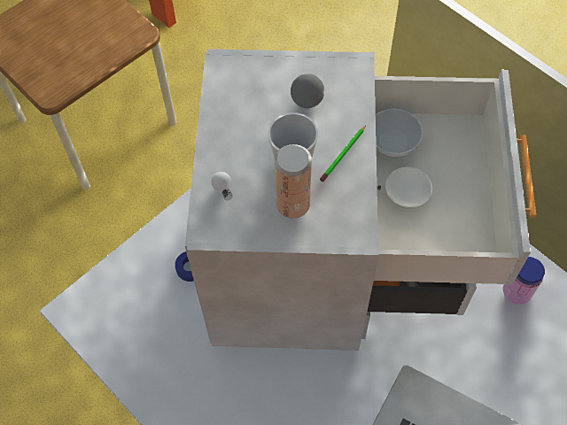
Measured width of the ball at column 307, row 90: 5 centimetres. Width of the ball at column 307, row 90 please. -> 5 centimetres
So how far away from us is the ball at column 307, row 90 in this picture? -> About 124 centimetres
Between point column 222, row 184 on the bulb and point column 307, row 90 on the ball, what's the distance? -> About 20 centimetres
